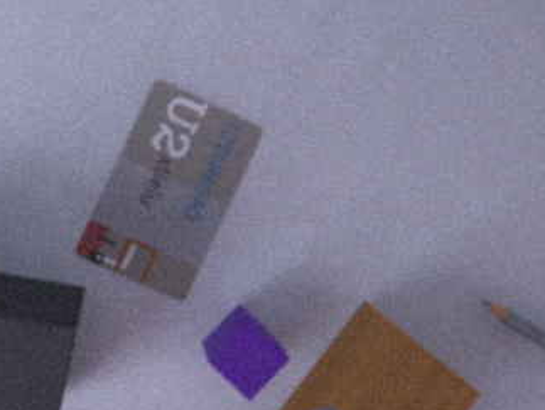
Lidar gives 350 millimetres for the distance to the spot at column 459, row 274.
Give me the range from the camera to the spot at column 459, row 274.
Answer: The camera is 350 millimetres from the spot at column 459, row 274.
